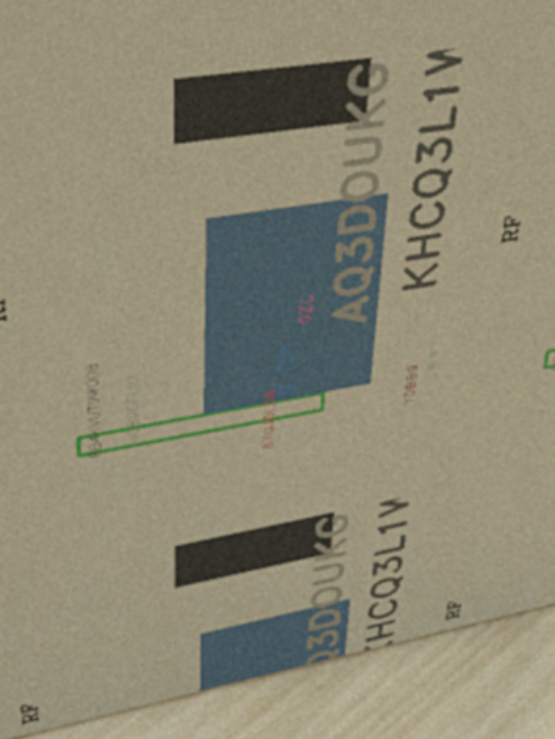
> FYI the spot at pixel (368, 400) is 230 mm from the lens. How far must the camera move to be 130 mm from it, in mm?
100 mm
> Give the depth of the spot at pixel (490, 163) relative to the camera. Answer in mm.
213 mm
